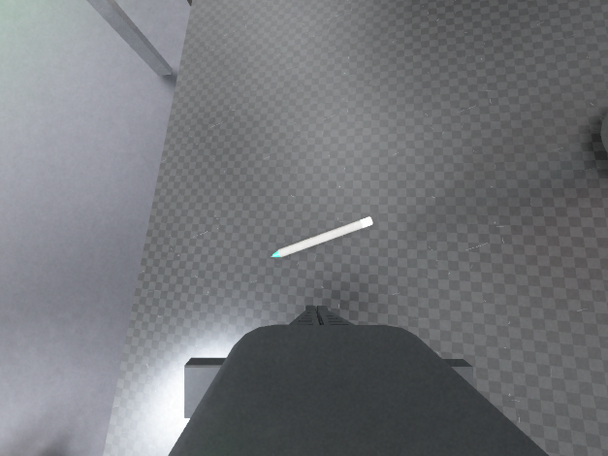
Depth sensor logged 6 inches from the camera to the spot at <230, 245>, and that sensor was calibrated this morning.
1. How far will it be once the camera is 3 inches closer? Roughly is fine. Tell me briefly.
It works out to 3 inches.
